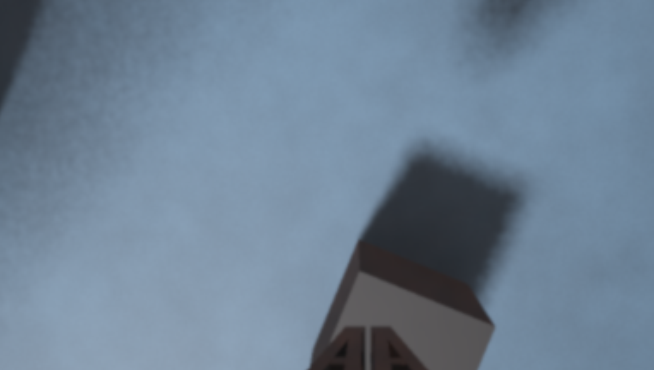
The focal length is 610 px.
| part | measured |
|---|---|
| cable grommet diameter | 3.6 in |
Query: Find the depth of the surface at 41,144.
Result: about 8.9 in
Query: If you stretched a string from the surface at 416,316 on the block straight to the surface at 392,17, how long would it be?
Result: about 4.1 in
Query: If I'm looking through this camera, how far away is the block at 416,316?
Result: about 7.2 in
